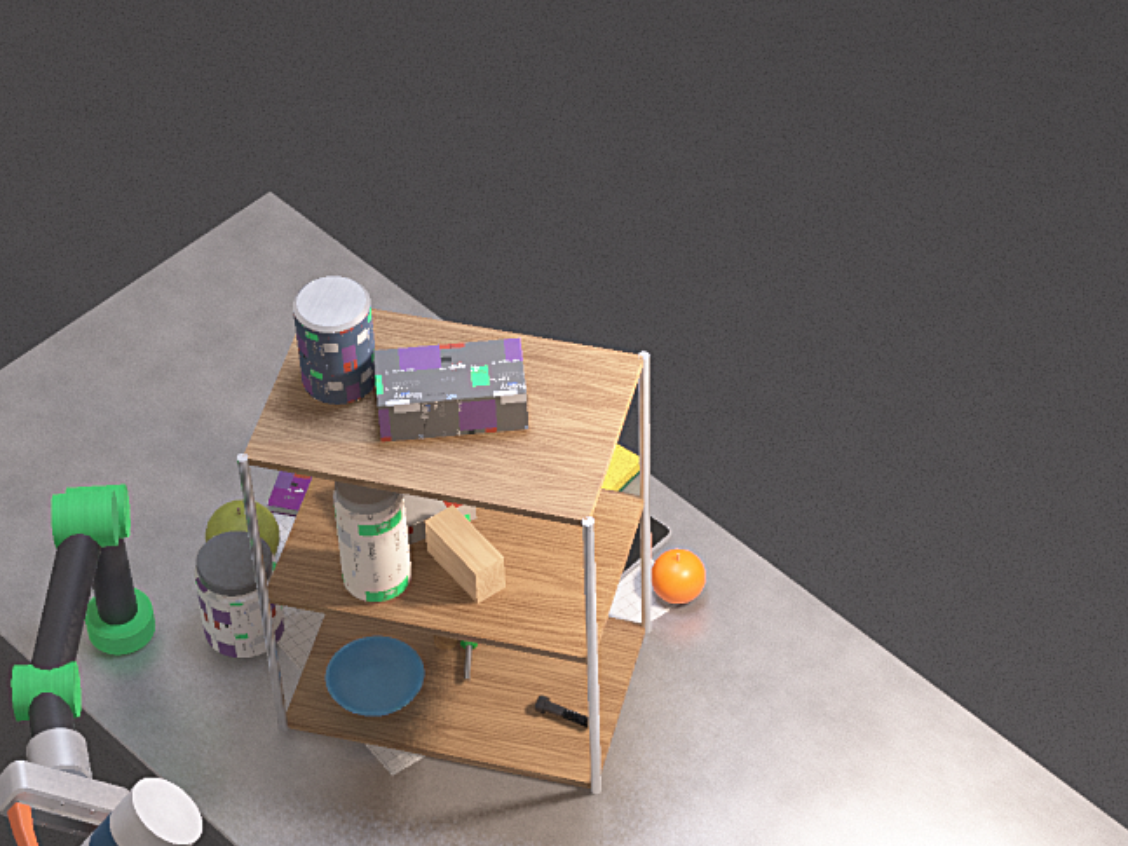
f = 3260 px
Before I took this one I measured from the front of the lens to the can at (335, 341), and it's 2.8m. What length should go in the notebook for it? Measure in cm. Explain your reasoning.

Distance from the camera: about 280.0 cm (from the question)
Endpoints: (329, 278), (341, 403)
Span in the image = sqrt((341 - 329)^2 + (403 - 278)^2) = 126 px
Physical span = distance from the camera * span in the image / focal length = 280.0 * 126 / 3260 = 10.8 cm
